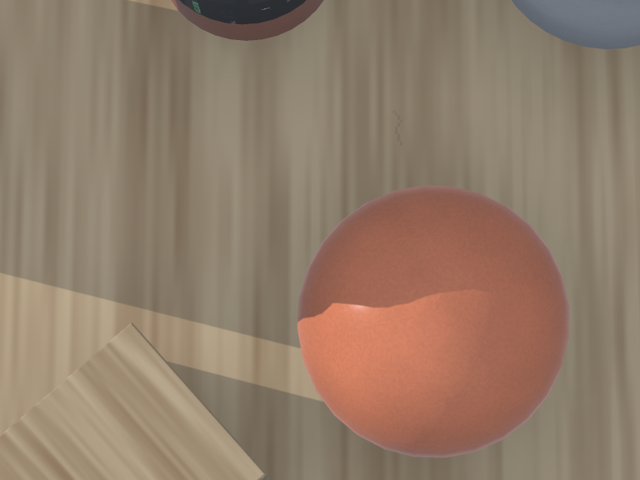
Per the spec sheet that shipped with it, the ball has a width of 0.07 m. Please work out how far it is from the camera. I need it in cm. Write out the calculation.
Physical size = 7.0 cm (your figure)
Edges: (301, 287), (564, 355)
Size in pixels = sqrt((564 - 301)^2 + (355 - 287)^2) = 272 px
Focal length: about 2750 px
Distance from the camera = focal length * physical size / size in pixels = 2750 * 7.0 / 272 = 70.8 cm
